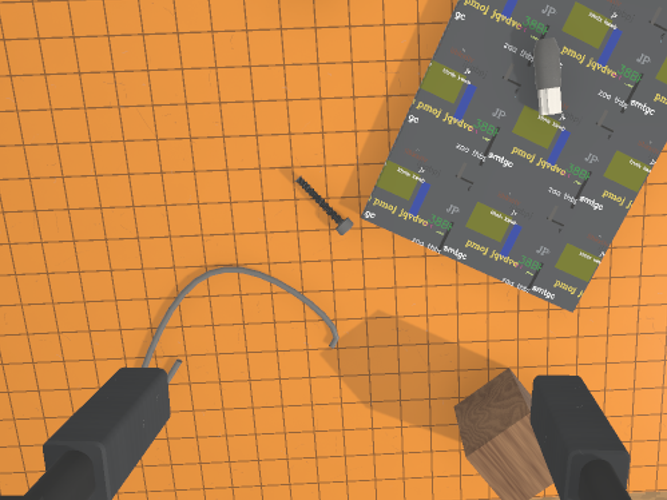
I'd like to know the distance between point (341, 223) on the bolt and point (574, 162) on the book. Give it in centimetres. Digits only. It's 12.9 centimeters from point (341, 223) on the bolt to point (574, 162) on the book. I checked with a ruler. 12.9
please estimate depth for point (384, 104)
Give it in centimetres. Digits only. 33.4
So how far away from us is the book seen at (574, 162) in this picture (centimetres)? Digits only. 32.2
